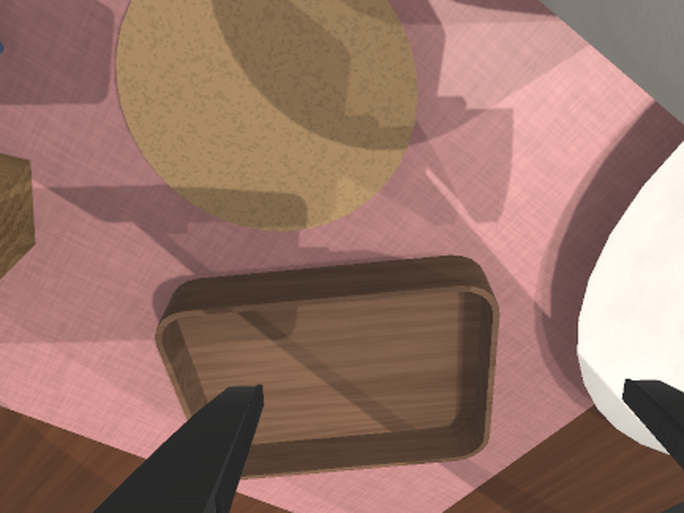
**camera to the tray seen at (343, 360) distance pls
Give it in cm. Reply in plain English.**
20.2 centimeters.

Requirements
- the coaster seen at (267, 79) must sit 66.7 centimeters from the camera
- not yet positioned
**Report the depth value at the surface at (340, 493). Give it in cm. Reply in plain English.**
25.7 centimeters or so.

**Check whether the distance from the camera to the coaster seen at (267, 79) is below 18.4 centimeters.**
Yes

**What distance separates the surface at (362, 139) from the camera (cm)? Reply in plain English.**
It's roughly 15 centimeters from the lens.

